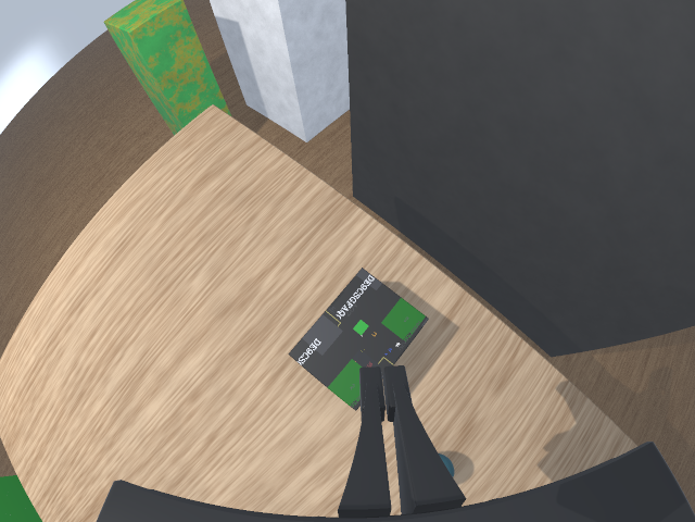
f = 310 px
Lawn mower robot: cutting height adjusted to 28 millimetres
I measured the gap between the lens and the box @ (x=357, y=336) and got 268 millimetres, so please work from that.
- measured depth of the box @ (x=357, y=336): 268 millimetres
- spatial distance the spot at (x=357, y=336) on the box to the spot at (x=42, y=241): 2046 millimetres
